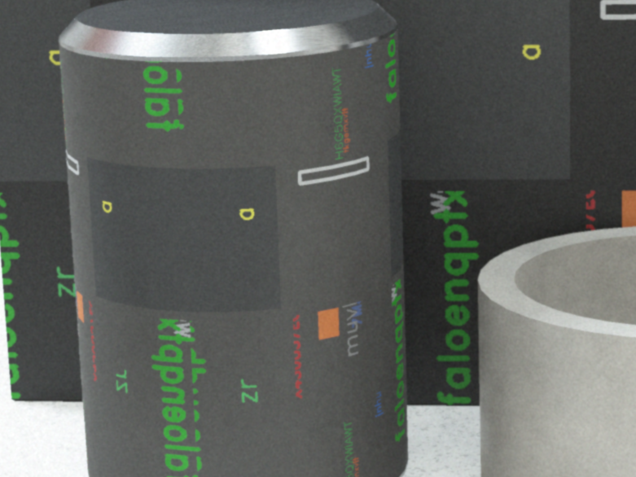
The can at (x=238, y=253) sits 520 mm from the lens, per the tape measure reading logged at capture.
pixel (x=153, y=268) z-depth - 526 mm
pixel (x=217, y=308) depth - 524 mm
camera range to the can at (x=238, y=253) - 520 mm
